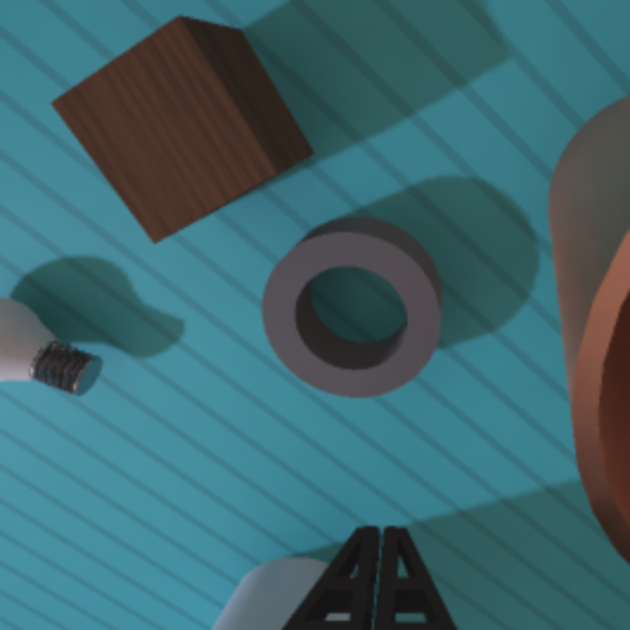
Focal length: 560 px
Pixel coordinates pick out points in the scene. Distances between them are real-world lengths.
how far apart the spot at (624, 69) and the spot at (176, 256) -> Around 140 millimetres.
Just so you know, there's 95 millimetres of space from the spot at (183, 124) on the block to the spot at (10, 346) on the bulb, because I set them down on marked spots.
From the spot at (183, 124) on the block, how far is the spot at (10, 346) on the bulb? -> 95 millimetres, going by the figure you gave.
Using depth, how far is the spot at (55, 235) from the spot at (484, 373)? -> I get 140 millimetres.
